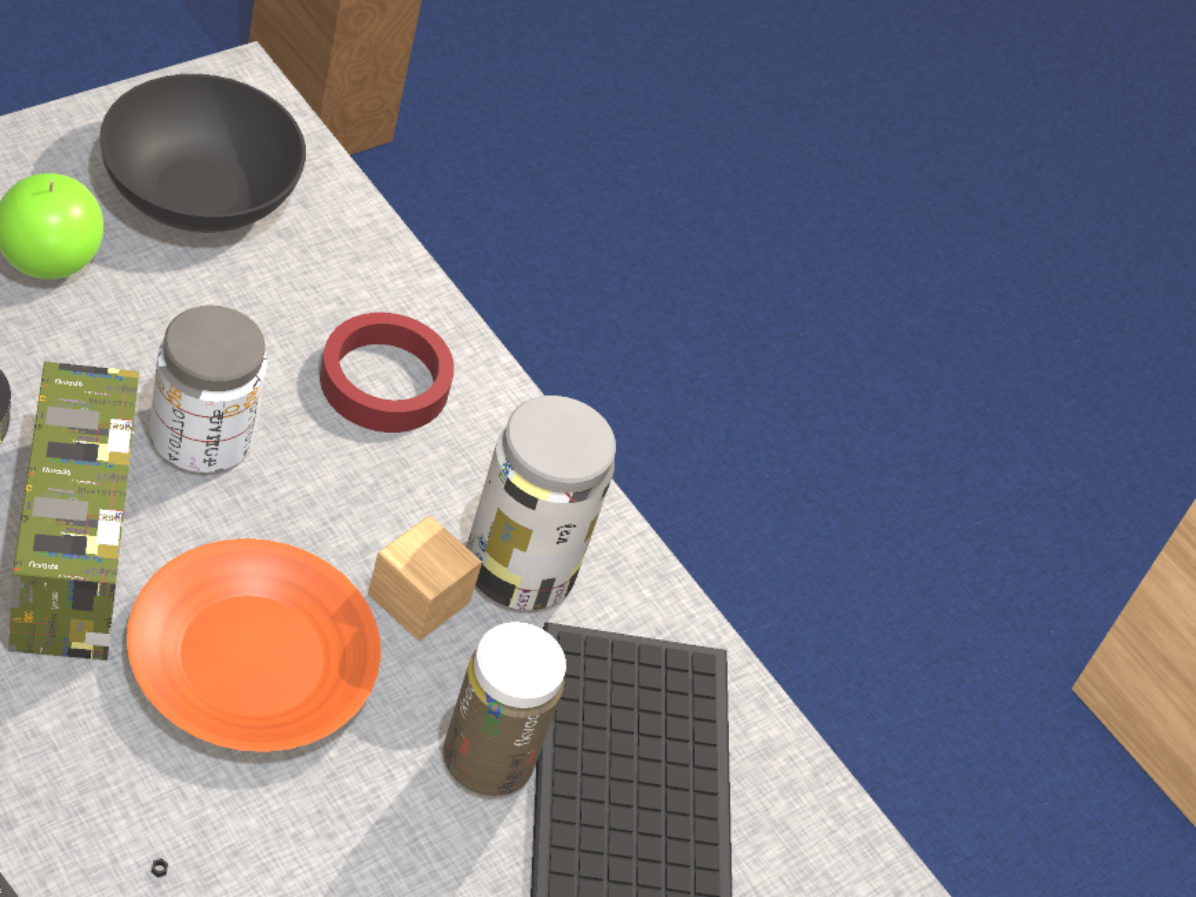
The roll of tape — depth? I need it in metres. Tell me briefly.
I'd estimate 1.71 metres.
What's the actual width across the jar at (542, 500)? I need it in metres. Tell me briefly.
Probably around 0.08 metres.
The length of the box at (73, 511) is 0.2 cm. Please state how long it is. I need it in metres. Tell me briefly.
Roughly 0.2 metres. The 0.2 cm figure must have the wrong number or unit.
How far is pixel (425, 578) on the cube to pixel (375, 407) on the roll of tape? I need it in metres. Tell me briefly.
Around 0.18 metres, point to point.
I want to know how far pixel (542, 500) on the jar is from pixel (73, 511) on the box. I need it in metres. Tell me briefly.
Around 0.31 metres.
